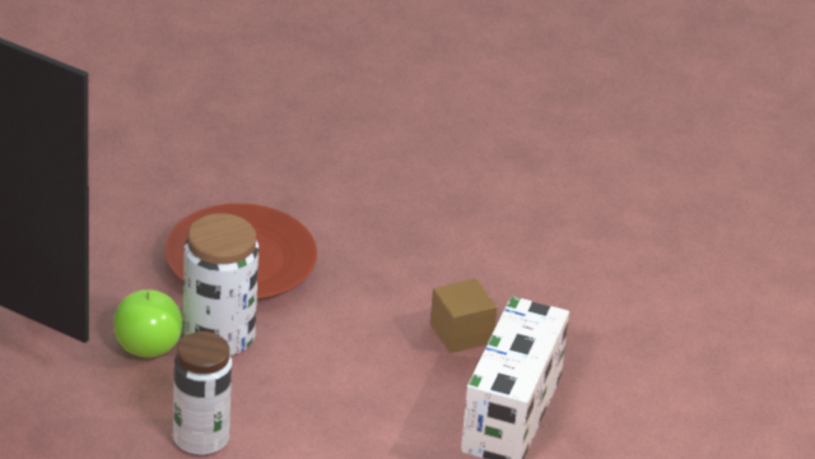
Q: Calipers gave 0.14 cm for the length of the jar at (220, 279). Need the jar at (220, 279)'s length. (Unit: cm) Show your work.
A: 0.14 cm can't be right, so I'll go by the picture.
Distance ~ 332.7 cm
Opposite edges: (218, 334), (223, 214)
Apparent span = sqrt((223 - 218)**2 + (334 - 214)**2) = 120 px
Focal length ~ 2930 px
Physical span = distance * apparent span / focal length = 332.7 * 120 / 2930 = 13.6 cm
